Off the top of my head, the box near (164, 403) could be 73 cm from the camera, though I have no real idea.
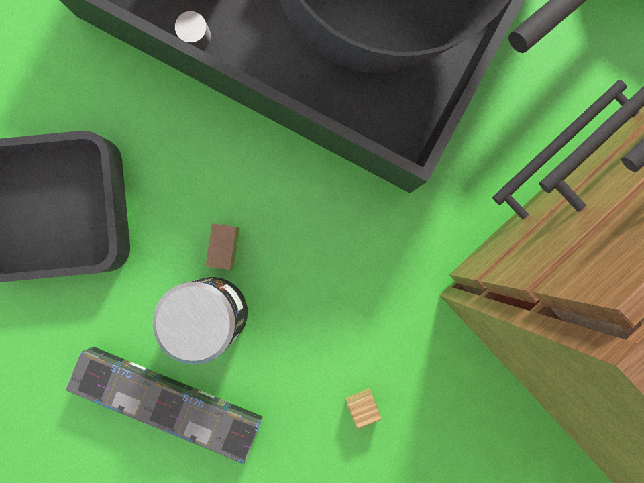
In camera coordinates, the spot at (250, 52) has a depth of 70.1 cm.
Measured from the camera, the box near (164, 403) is 66.4 cm away.
